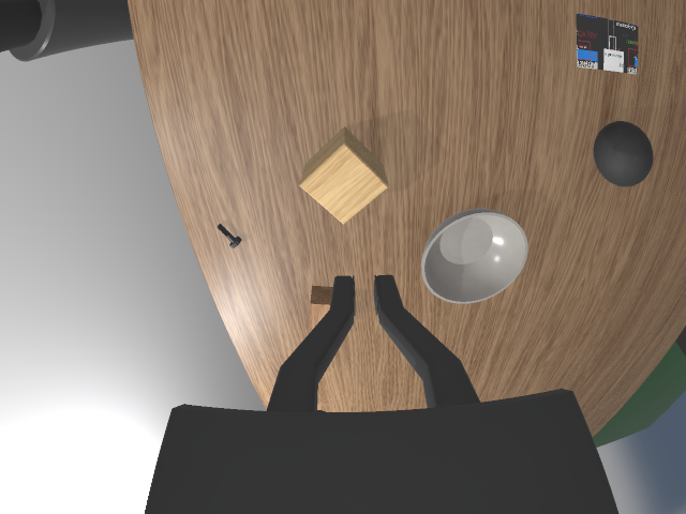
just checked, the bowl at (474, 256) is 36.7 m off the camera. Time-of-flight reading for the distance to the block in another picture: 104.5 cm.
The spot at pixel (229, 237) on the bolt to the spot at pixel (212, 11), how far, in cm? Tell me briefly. Somewhere around 22.3 cm.
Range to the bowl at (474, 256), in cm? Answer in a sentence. Roughly 36.7 cm. The 36.7 m figure must have the wrong number or unit.
